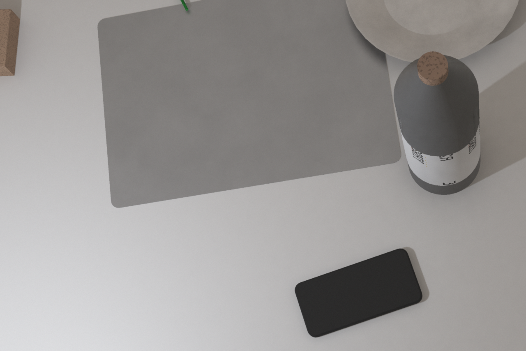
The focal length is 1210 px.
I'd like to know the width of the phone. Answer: 0.07 m
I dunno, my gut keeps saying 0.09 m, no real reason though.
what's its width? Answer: 0.07 m
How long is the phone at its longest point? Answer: 0.14 m
